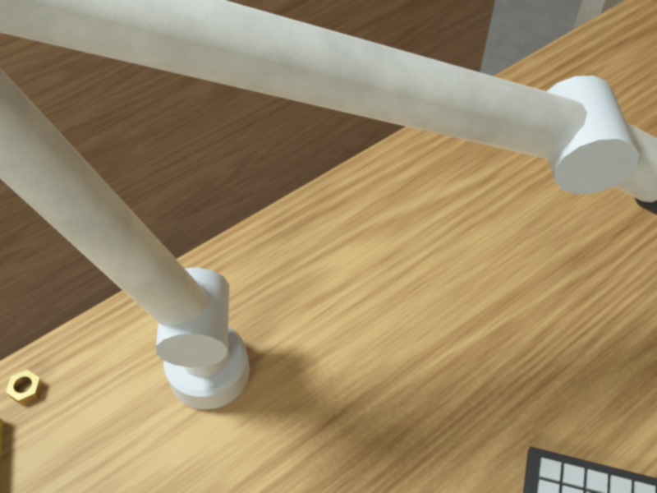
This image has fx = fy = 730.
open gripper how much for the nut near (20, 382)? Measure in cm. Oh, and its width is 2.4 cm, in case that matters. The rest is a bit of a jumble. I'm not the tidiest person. The answer is 2.4cm.
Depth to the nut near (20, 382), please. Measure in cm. That's 50.5cm.
